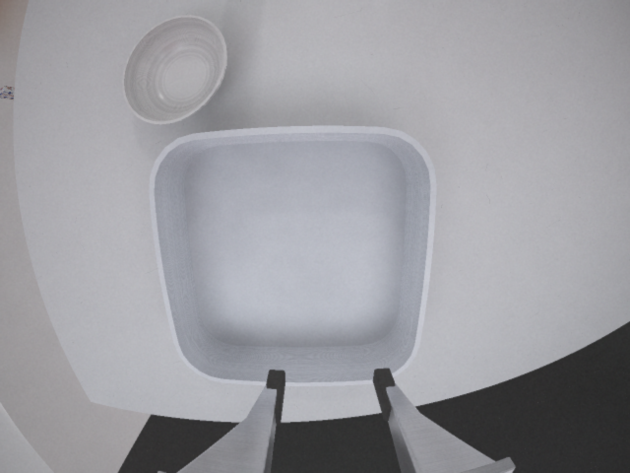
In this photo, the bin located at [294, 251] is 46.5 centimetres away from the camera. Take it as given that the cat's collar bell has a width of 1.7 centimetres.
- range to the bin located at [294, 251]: 46.5 centimetres.
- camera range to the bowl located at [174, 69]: 39.2 centimetres.
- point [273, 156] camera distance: 43.1 centimetres.
